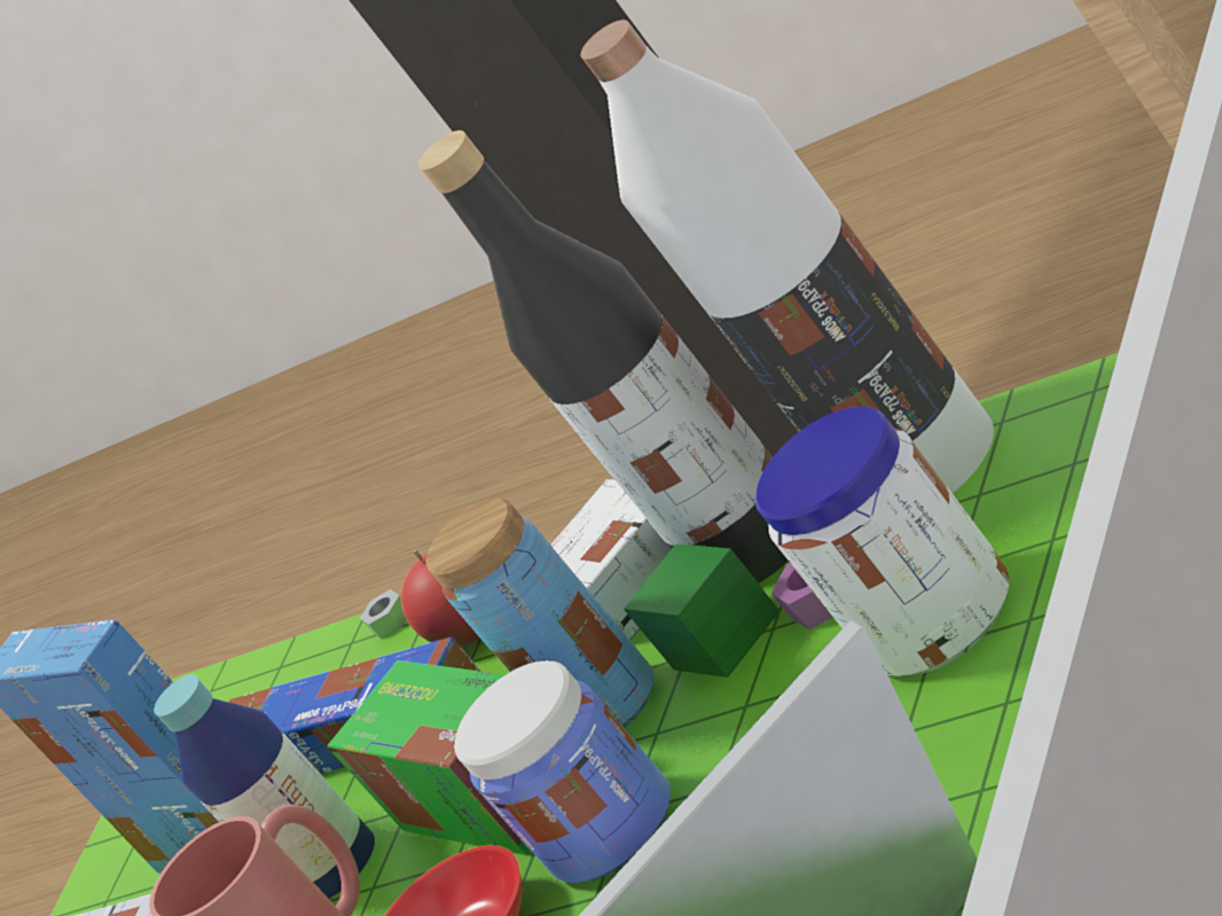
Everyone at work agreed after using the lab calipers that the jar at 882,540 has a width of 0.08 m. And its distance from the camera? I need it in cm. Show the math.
Real size ≈ 8.0 cm (your figure)
Endpoints: (816, 593), (949, 490)
Apparent size = √((949 - 816)² + (593 - 490)²) = 168 px
Focal length ≈ 3790 px
Depth = focal length · real size / apparent size = 3790 · 8.0 / 168 = 180.5 cm
